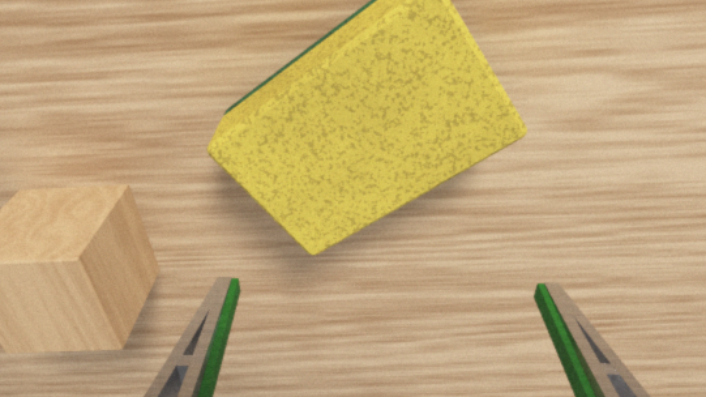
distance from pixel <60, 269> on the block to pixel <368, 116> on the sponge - 12.9 cm
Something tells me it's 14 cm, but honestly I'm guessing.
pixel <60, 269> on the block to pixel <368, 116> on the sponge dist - 12.9 cm
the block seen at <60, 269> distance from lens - 18.7 cm
